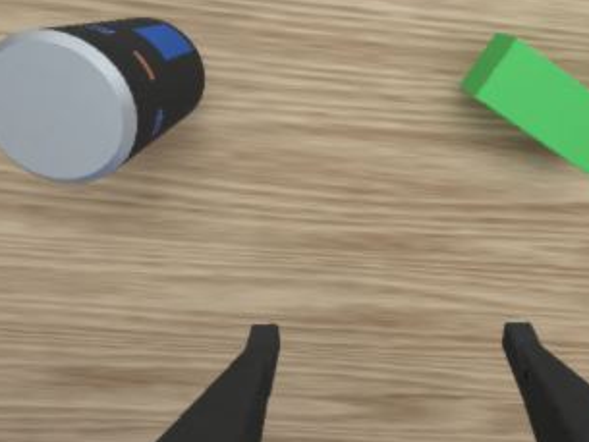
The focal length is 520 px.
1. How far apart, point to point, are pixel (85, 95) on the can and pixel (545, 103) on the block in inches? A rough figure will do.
Close to 9 inches.
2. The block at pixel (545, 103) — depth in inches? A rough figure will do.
11 inches.
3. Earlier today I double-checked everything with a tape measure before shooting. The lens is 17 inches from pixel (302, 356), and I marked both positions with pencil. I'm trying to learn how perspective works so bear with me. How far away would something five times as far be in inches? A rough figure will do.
Going by the figure you gave, it's 85 inches.
